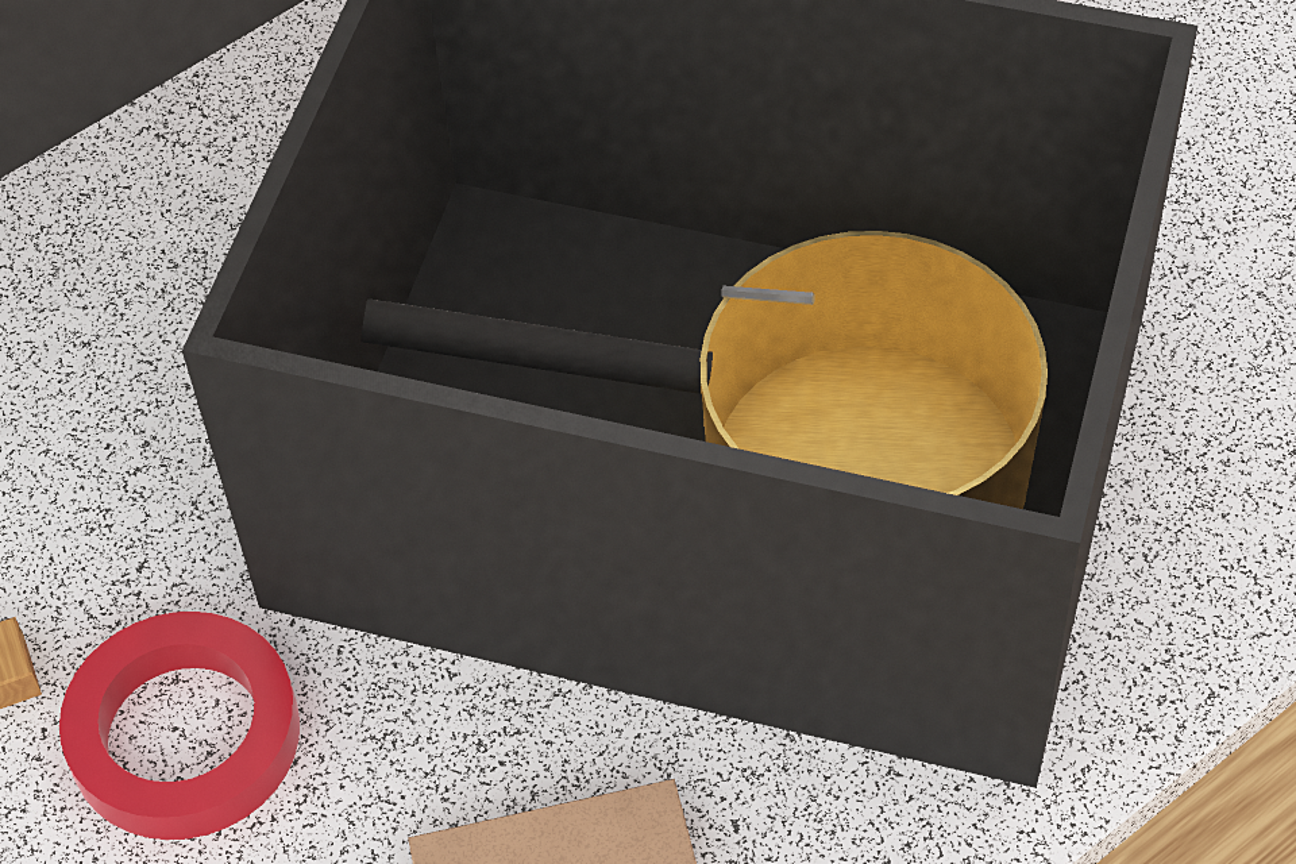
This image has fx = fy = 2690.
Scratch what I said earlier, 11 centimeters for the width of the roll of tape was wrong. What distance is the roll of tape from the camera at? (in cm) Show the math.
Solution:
True size ≈ 11.2 cm
Endpoints: (68, 763), (292, 688)
Apparent size = √((292 − 68)² + (763 − 688)²) = 236 px
Distance = focal length × true size ÷ apparent size = 2690 × 11.2 ÷ 236 = 127.7 cm
